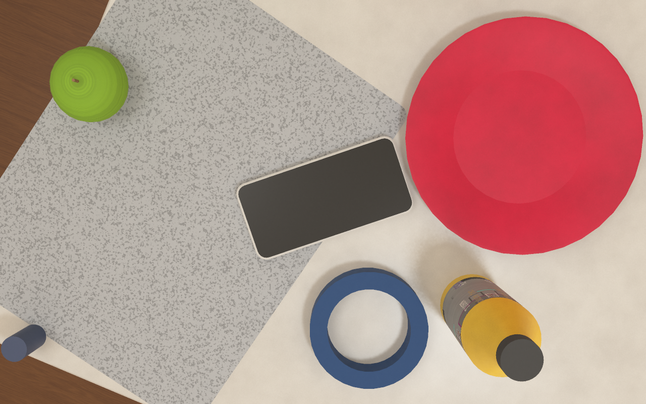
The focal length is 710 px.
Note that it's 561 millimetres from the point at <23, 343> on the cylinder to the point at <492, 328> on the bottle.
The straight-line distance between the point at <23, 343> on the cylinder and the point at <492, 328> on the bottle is 561 millimetres.
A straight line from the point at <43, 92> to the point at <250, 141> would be 1254 millimetres long.
